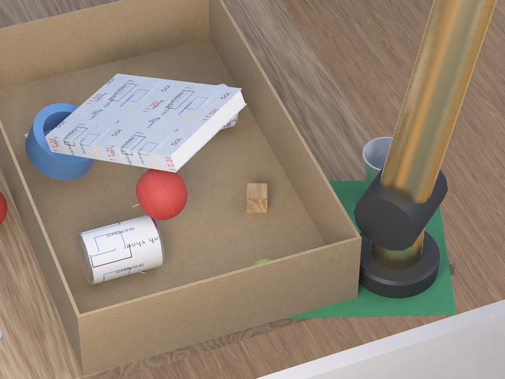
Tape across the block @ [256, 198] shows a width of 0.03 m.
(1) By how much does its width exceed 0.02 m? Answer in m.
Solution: 0.01 m
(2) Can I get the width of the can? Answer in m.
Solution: 0.07 m
